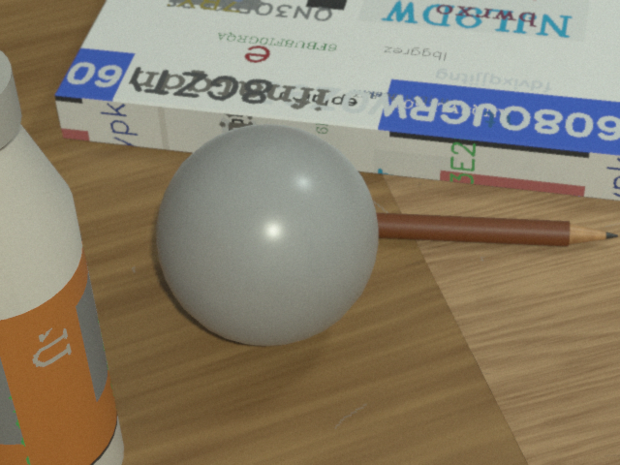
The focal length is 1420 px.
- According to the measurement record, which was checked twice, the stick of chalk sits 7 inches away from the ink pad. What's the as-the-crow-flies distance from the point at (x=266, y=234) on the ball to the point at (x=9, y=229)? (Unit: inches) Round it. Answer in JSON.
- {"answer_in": 3}
